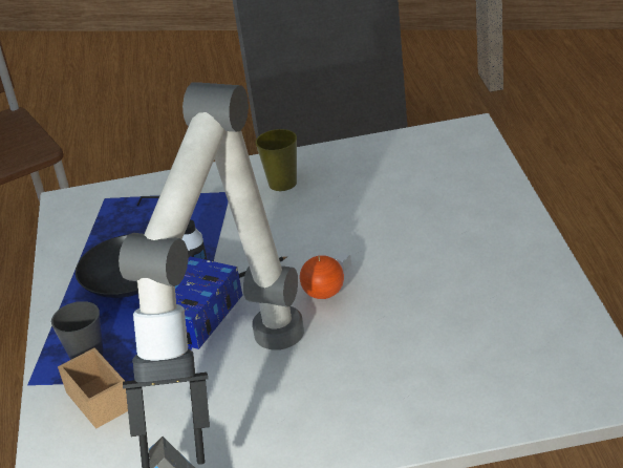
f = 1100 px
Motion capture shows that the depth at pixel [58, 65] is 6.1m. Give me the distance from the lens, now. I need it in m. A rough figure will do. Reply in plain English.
The camera sees pixel [58, 65] at a depth of 6.1m.

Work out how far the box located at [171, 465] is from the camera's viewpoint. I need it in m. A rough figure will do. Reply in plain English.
The camera is separated from the box located at [171, 465] by 1.8m.

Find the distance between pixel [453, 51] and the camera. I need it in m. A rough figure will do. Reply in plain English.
The camera depth at pixel [453, 51] is 5.7m.

